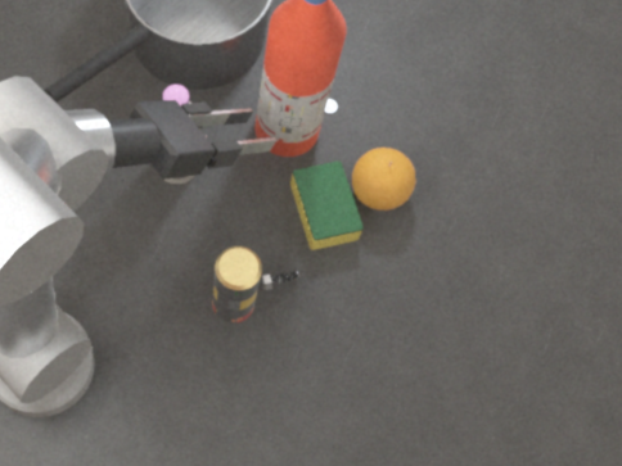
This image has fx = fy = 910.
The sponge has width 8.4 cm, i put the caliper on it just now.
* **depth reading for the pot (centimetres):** 154.3
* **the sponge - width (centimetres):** 8.4
